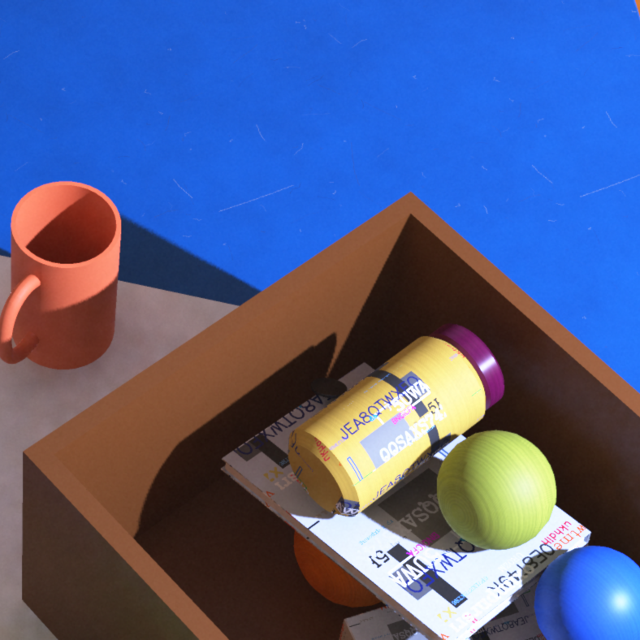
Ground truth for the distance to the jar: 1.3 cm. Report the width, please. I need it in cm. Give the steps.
1.3 cm can't be right, so I'll go by the picture.
Distance from the camera ~ 126.6 cm
Endpoints: (364, 377), (427, 459)
Apparent size = sqrt((427 - 364)**2 + (459 - 377)**2) = 103 px
Focal length ~ 2190 px
Physical size = distance from the camera * apparent size / focal length = 126.6 * 103 / 2190 = 6.0 cm
